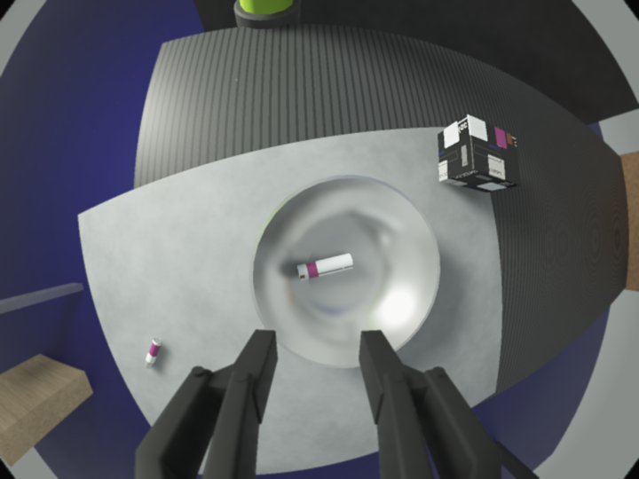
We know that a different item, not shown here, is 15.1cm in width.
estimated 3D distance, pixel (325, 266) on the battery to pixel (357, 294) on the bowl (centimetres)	4.9
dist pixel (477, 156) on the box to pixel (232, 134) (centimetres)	24.6
